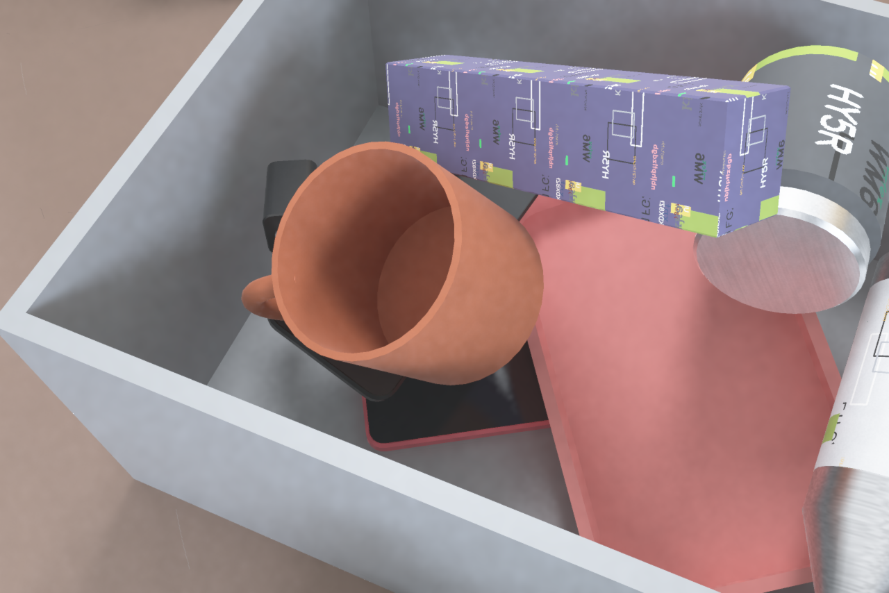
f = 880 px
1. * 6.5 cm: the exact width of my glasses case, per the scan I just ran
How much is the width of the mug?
Approx. 8 cm
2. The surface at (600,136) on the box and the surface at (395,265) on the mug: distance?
Approx. 12.8 cm
